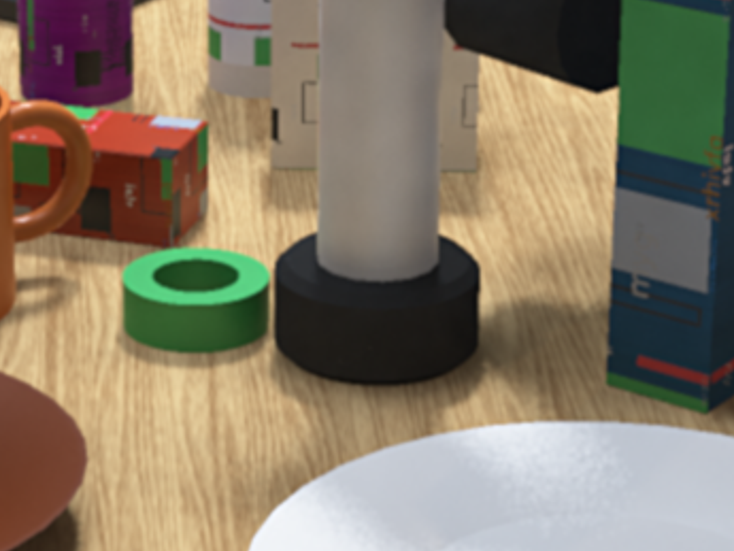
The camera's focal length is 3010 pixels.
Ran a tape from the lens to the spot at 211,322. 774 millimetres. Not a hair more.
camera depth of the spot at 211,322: 774 millimetres
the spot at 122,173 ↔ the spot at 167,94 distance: 130 millimetres
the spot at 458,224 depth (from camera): 863 millimetres
